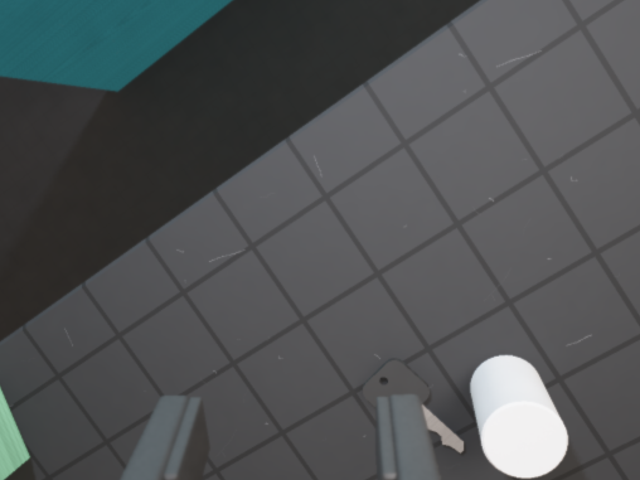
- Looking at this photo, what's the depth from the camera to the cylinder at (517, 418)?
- Approx. 20.5 cm.
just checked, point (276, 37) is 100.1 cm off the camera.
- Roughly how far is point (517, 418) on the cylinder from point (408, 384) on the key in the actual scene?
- Approx. 5.9 cm.
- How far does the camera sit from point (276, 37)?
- 100.1 cm.
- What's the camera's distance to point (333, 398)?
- Approx. 26.5 cm.
